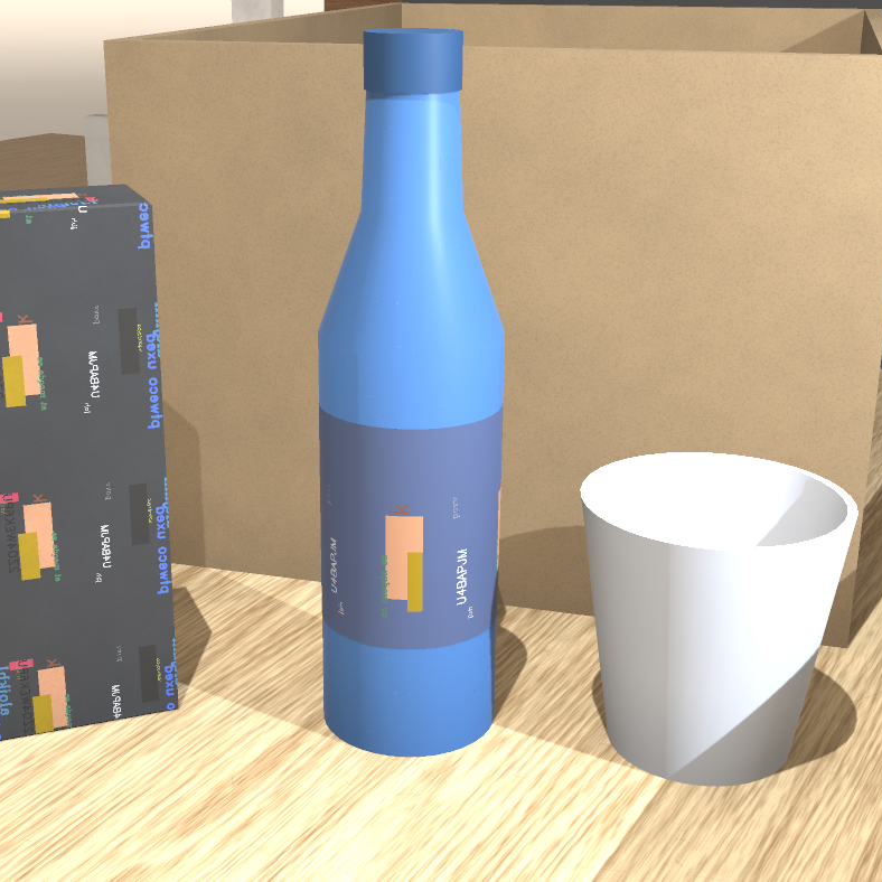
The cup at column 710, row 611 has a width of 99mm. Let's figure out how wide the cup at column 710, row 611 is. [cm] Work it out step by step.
Actual size ≈ 9.9 cm (your figure)
There's nothing to calculate: the width is 9.9 cm.
